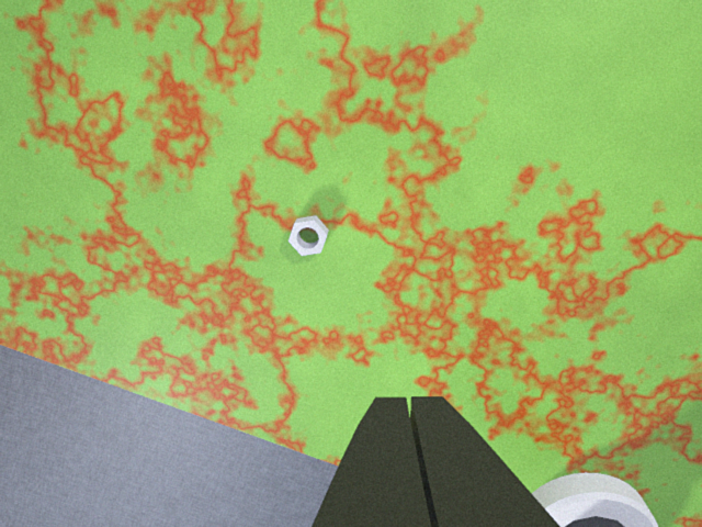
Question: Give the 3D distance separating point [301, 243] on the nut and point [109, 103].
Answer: around 5 inches

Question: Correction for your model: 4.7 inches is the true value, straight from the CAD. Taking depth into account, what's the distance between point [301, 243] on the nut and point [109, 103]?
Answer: 4.7 inches

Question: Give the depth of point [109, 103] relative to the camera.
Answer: around 10.2 inches

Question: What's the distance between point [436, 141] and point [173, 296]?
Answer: around 6.7 inches

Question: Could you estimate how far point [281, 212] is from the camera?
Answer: around 10.8 inches

